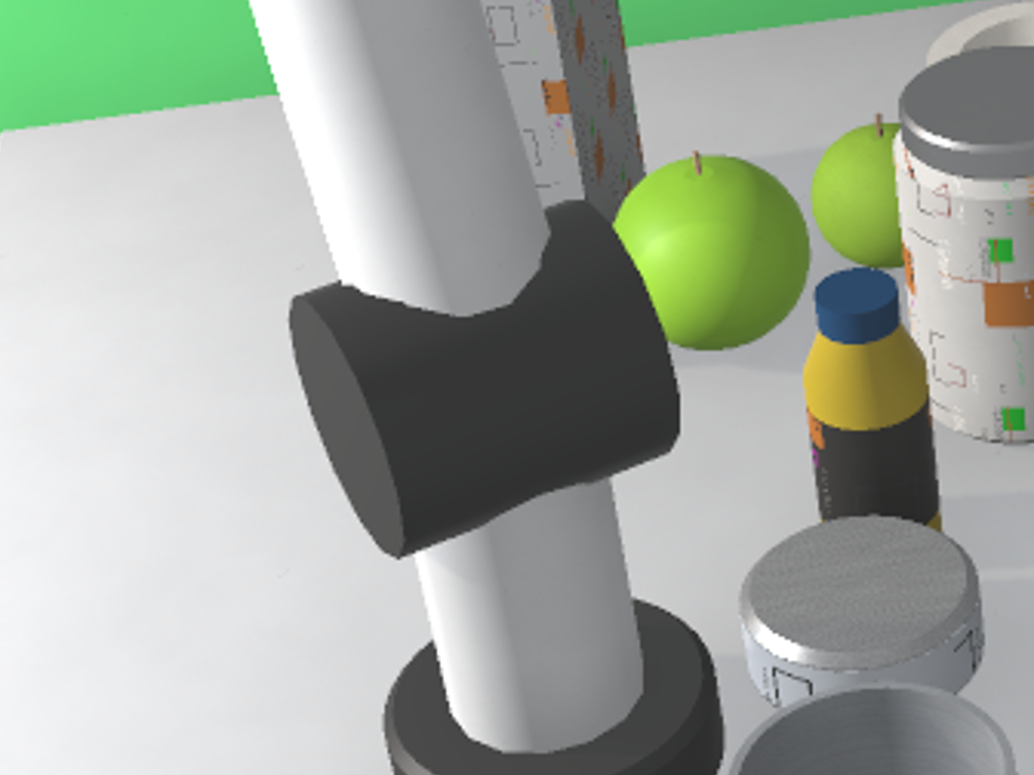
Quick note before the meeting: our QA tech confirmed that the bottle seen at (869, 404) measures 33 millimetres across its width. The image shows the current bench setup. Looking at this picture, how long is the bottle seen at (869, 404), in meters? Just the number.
0.069
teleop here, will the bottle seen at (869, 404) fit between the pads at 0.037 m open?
Yep
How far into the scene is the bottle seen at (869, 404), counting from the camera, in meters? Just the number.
0.793
